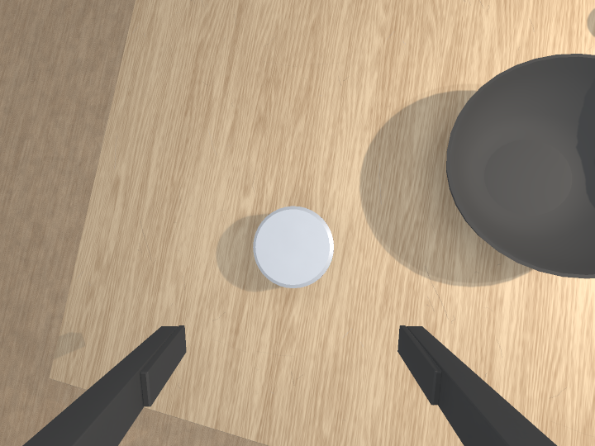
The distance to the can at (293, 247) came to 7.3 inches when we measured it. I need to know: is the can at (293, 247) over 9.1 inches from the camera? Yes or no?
No

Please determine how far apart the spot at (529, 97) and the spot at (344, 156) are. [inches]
5.5

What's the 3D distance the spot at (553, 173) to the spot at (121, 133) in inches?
15.2

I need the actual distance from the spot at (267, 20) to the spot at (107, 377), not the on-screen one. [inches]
11.7

